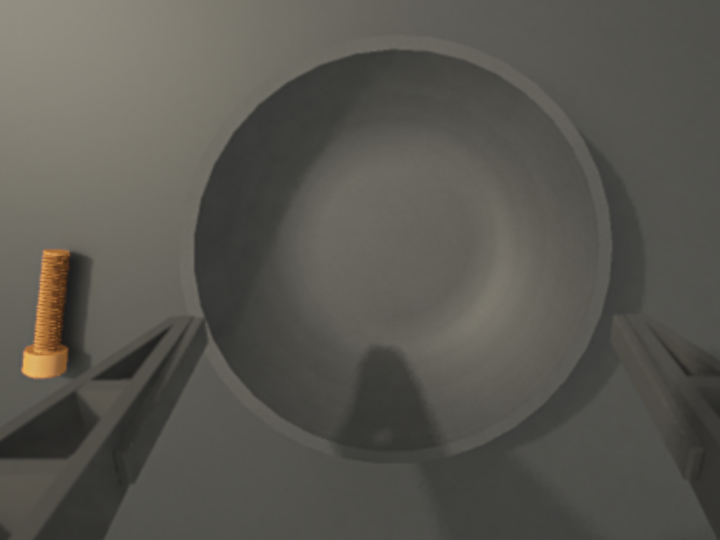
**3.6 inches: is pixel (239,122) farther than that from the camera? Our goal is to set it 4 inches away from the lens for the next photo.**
Yes.

